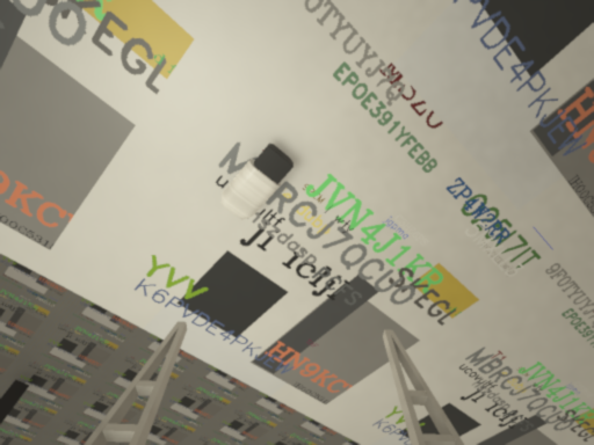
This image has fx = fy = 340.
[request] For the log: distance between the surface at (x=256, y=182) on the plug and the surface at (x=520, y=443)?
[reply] About 48 centimetres.
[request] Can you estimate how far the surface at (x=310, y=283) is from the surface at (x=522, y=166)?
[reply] About 18.8 centimetres.
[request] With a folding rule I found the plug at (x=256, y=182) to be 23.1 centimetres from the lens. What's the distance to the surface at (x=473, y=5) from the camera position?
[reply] About 19.9 centimetres.
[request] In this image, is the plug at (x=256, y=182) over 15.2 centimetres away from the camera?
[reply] Yes.
